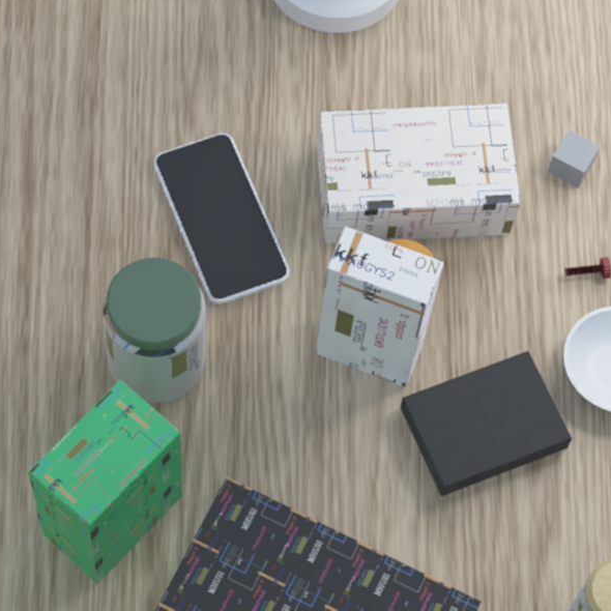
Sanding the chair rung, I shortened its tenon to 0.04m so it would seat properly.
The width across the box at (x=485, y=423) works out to 0.12m.
